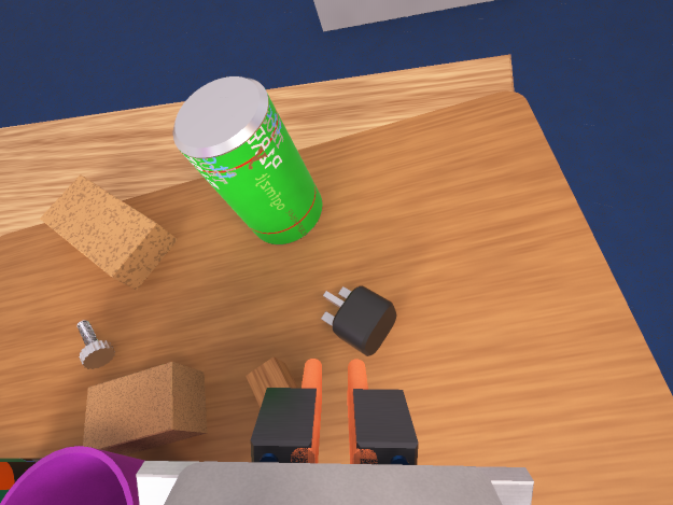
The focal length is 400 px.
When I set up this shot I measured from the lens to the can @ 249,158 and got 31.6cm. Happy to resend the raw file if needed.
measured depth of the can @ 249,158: 31.6cm
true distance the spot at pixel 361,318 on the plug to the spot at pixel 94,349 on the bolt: 28.2cm
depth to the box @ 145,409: 33.5cm
